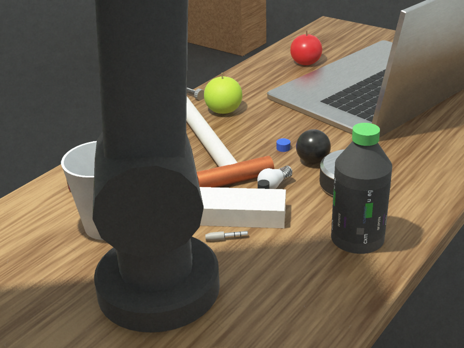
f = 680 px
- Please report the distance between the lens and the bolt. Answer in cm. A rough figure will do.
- About 117 centimetres.
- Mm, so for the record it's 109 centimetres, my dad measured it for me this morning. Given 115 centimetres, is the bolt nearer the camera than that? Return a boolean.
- true
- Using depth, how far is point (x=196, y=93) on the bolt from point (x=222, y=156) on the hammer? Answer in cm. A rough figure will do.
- 22 centimetres
